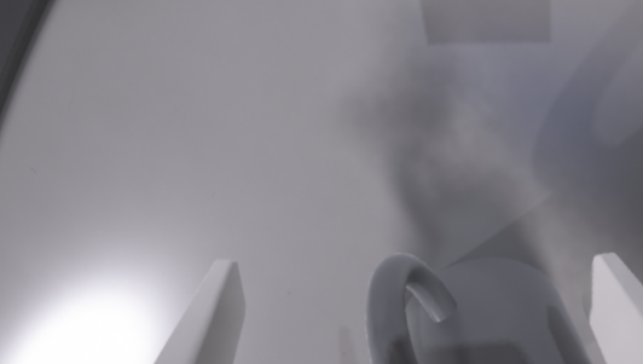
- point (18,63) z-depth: 19 centimetres
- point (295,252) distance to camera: 19 centimetres
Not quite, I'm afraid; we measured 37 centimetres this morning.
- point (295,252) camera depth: 37 centimetres
